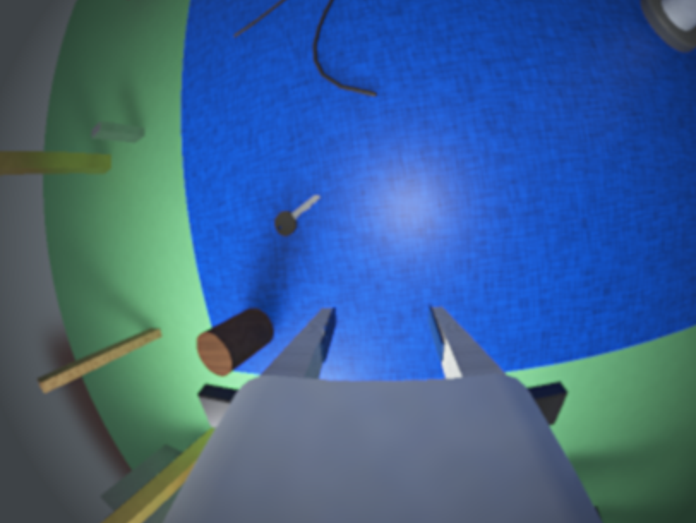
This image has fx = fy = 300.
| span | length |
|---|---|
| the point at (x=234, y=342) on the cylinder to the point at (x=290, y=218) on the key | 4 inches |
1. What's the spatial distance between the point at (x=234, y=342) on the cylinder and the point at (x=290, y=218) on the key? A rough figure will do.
4 inches
